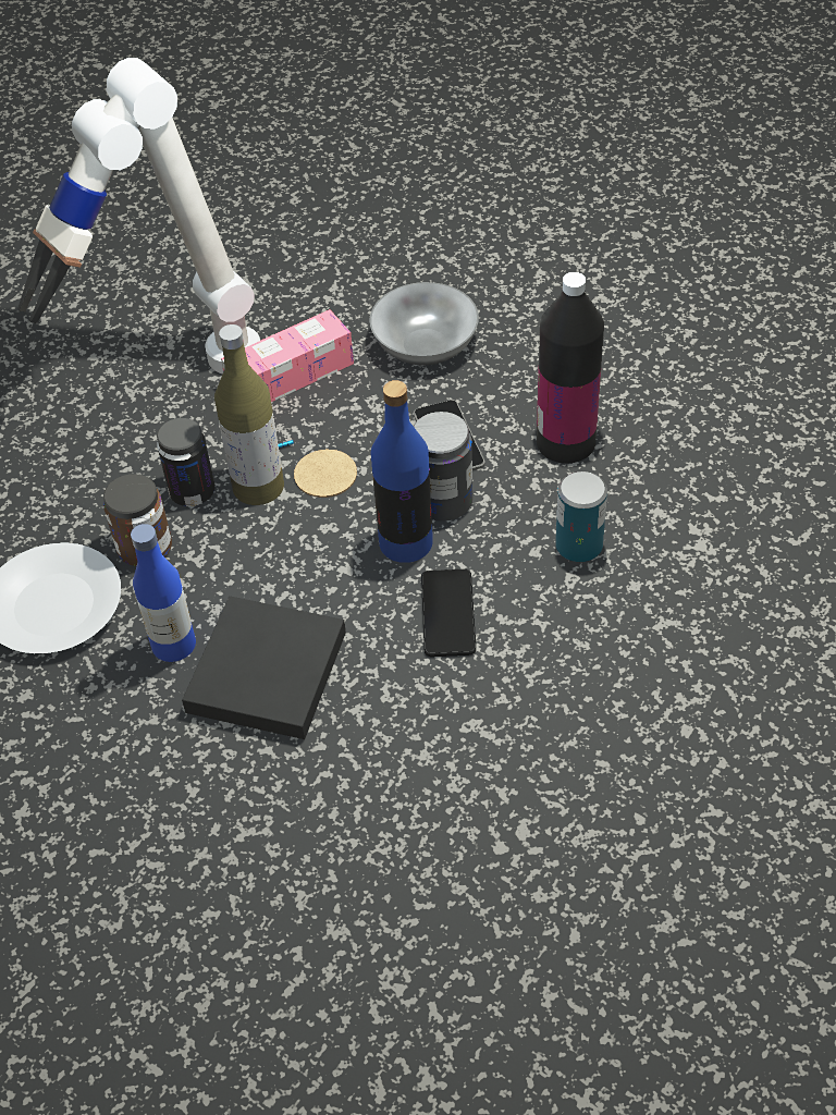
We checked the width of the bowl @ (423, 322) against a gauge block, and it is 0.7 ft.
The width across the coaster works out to 0.4 ft.
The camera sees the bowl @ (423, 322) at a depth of 10.2 ft.
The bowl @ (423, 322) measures 0.7 ft across.
